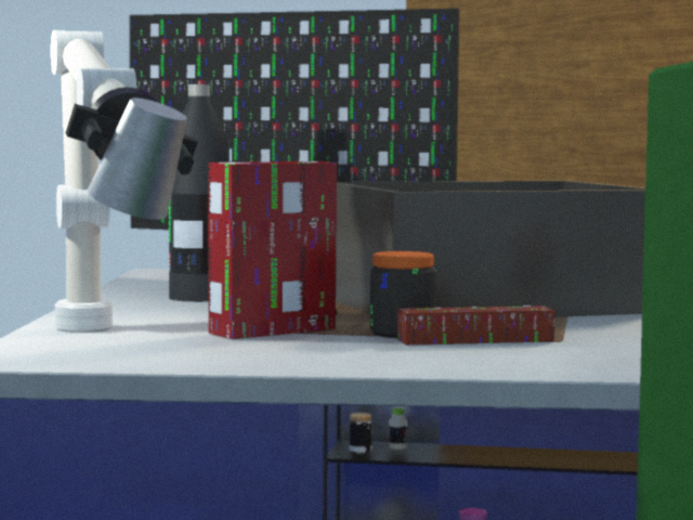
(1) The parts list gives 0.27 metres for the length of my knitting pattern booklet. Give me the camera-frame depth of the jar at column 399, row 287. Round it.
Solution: ~1.8 metres
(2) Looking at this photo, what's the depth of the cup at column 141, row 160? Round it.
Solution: ~1.4 metres
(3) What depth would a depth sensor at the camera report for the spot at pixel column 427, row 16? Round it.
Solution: ~2.3 metres
